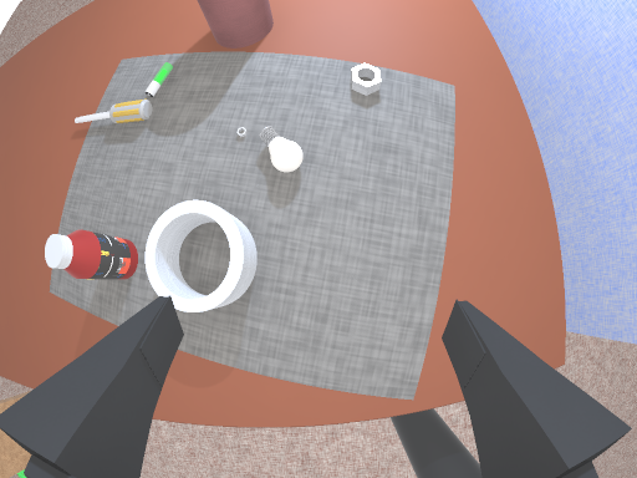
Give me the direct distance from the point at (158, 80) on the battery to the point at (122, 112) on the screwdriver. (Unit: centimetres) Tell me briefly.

roughly 6.4 cm

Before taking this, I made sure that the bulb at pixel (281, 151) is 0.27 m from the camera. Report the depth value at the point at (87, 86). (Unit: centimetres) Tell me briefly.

33.4 cm.

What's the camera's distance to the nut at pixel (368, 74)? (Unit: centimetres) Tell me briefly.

The depth is 30.5 cm.

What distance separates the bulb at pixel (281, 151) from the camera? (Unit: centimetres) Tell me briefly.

The stated value is 27 cm.

